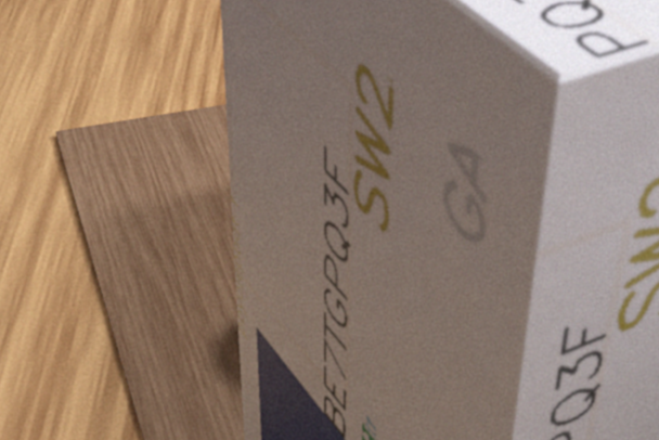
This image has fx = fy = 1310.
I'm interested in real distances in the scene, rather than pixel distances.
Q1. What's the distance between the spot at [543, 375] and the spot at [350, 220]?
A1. Approx. 5 centimetres.

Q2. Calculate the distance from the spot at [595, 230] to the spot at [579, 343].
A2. Approx. 2 centimetres.

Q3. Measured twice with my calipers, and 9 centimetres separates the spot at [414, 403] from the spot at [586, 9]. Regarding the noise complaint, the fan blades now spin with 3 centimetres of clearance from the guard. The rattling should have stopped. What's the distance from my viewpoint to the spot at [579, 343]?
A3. Approx. 21 centimetres.

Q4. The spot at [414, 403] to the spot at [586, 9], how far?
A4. 9 centimetres.

